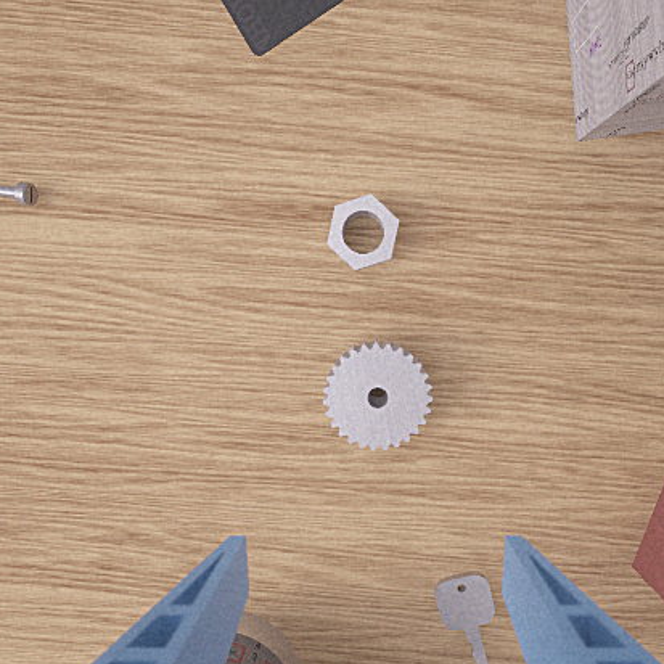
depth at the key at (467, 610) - 22 cm
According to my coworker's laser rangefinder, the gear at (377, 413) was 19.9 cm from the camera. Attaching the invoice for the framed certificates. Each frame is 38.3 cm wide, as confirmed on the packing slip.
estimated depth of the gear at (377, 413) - 19.9 cm
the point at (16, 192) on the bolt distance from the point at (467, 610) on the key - 26.1 cm
